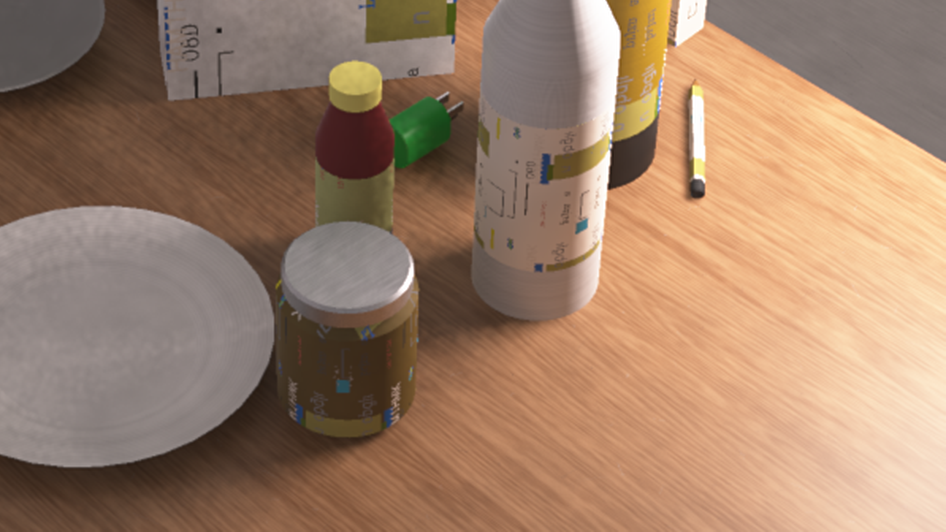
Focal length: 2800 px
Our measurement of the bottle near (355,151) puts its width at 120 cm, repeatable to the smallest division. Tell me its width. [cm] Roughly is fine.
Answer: About 4 cm, going by the photo. Is 120 cm a typo?
